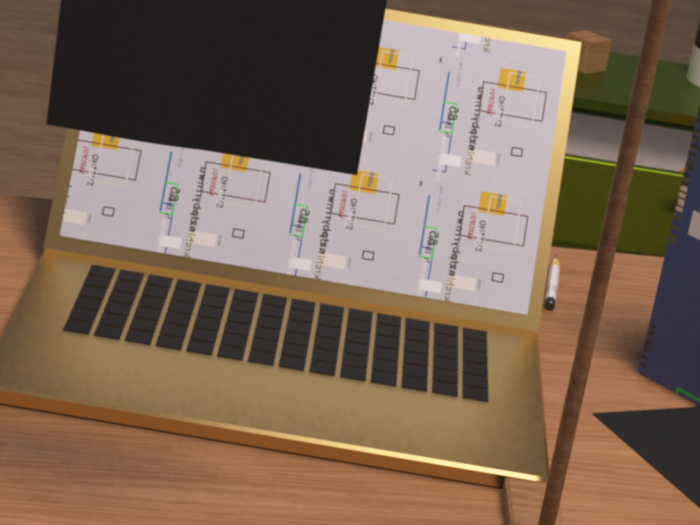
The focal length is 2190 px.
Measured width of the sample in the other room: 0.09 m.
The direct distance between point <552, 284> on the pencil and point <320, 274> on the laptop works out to 0.19 m.
